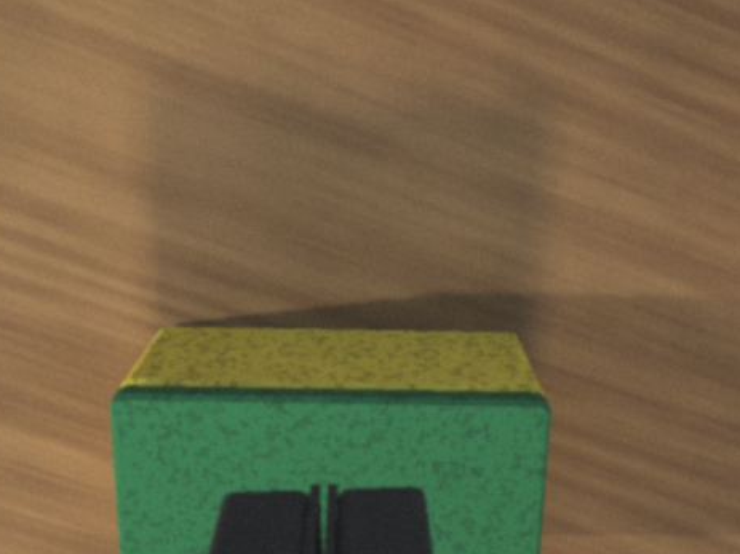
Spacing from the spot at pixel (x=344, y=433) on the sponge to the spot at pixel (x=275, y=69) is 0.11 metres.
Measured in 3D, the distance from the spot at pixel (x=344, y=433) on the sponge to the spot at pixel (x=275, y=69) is 0.11 metres.
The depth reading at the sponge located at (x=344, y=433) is 0.227 metres.
